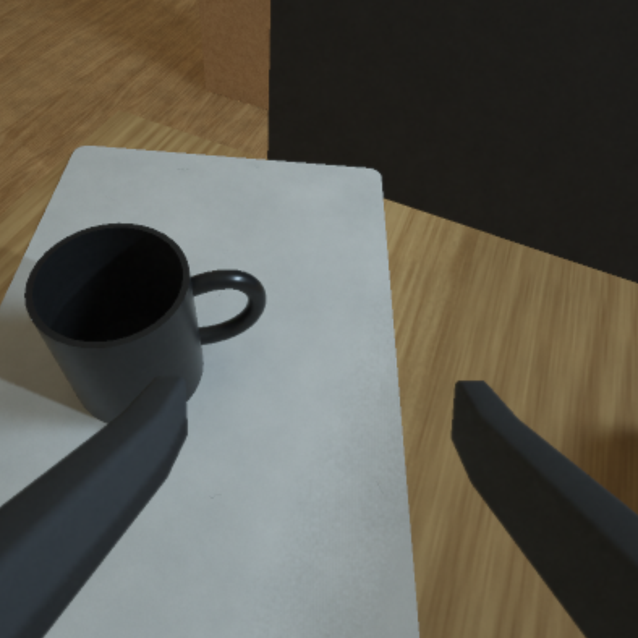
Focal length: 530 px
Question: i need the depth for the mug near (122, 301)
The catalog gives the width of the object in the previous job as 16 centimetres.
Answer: 29.8 centimetres

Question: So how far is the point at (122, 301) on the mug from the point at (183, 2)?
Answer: 238 centimetres

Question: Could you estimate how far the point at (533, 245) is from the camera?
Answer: 79 centimetres

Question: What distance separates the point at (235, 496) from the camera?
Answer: 26.9 centimetres

